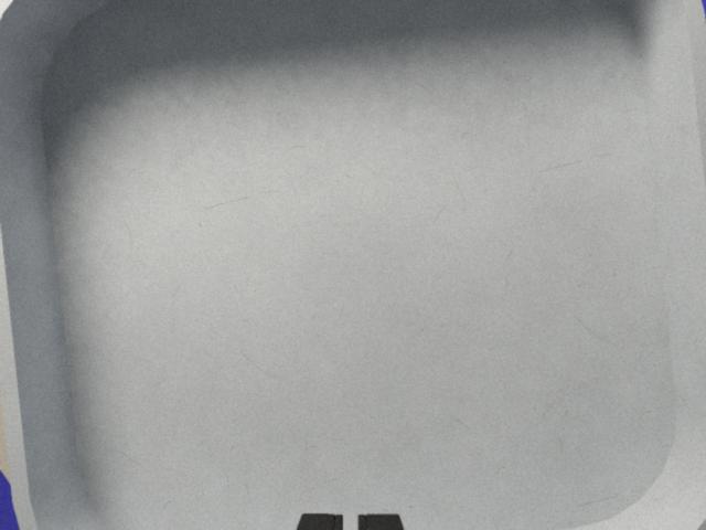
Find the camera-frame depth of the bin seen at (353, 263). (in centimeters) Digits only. 32.6
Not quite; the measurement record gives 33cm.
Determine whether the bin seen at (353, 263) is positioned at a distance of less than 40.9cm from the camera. yes
